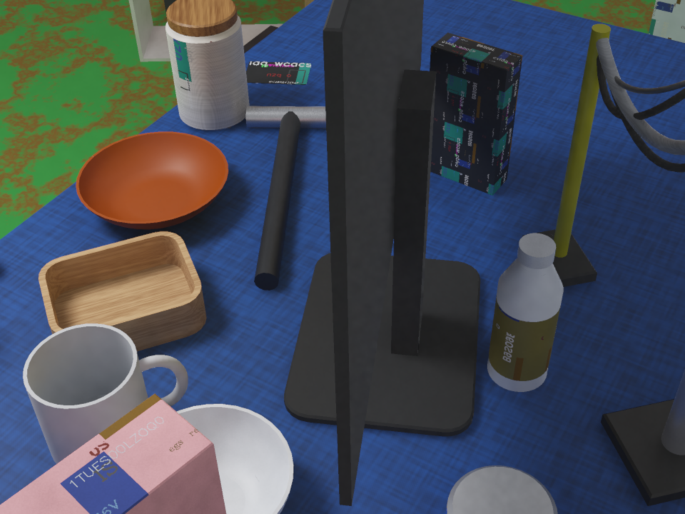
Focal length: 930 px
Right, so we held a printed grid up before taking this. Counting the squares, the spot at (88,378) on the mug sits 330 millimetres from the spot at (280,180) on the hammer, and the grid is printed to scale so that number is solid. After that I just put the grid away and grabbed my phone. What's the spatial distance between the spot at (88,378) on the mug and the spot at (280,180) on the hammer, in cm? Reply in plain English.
The vector from the spot at (88,378) on the mug to the spot at (280,180) on the hammer has a length of 33 centimetres.
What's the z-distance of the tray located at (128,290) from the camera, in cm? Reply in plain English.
Relative to the camera, the tray located at (128,290) sits at a depth of 95.3 centimetres.
